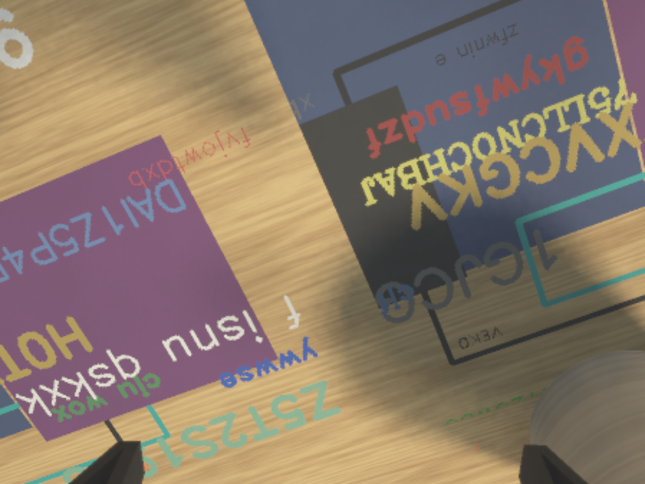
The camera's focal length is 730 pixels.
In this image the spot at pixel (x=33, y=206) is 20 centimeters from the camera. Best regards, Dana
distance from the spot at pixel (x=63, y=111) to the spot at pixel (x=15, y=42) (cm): 2
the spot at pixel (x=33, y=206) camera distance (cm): 20
